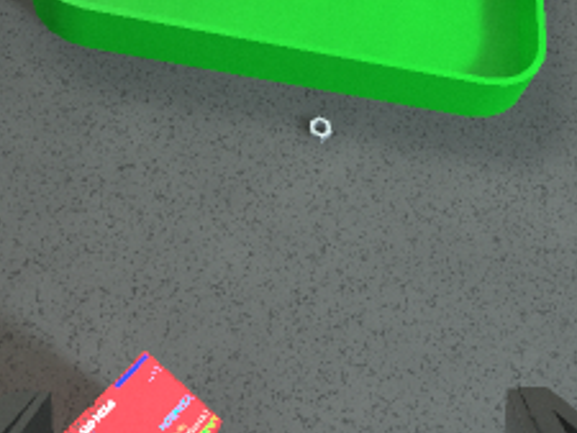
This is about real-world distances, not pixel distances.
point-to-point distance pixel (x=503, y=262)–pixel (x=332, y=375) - 9.8 cm
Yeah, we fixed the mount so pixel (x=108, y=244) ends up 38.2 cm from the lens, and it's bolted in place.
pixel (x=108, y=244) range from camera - 38.2 cm
